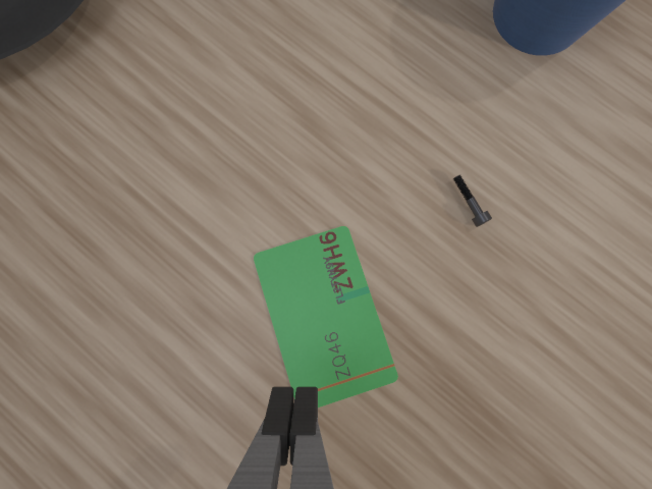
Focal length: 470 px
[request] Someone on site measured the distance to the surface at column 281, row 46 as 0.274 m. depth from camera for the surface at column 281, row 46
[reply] 0.274 m
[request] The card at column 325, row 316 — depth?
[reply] about 0.245 m
